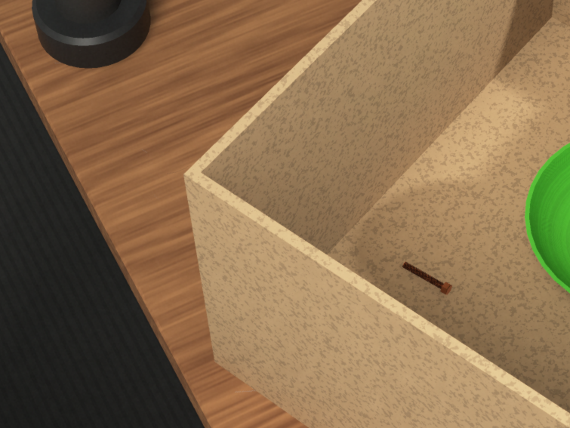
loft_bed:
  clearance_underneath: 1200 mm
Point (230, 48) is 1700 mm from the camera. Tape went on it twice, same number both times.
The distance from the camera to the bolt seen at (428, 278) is 1539 mm.
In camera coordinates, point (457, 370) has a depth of 1233 mm.
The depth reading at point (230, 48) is 1700 mm.
